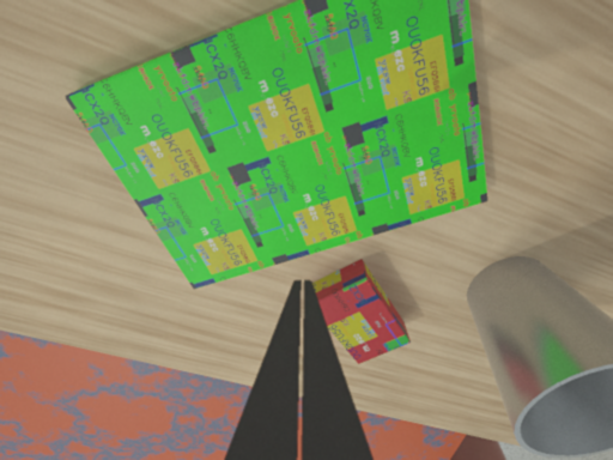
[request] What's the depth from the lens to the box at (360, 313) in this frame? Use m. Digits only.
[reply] 0.266
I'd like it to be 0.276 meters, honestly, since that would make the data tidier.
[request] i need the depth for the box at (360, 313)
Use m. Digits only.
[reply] 0.266
